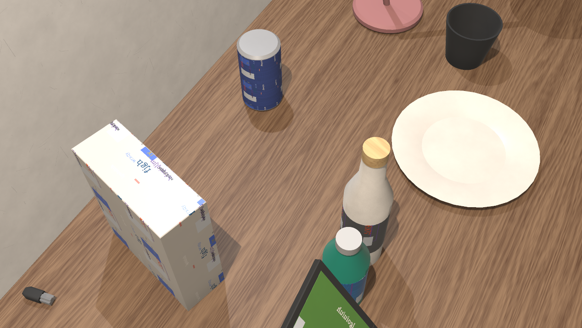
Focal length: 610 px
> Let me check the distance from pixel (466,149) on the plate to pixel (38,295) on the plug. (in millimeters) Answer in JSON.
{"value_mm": 645}
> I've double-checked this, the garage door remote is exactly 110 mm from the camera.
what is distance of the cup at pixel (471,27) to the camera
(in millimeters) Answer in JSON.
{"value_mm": 1052}
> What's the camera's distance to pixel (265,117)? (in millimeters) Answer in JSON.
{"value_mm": 987}
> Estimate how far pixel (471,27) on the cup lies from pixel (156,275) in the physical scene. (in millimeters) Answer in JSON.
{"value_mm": 667}
